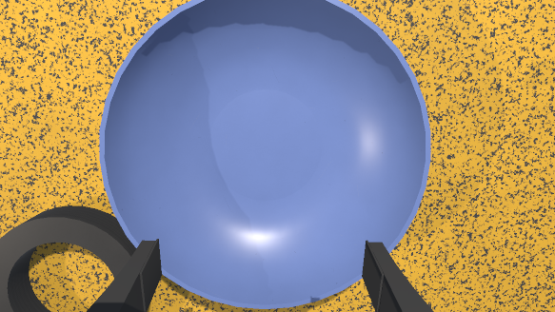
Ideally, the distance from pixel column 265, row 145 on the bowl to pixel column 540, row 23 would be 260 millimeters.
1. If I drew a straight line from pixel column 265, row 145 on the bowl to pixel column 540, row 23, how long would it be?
202 millimeters
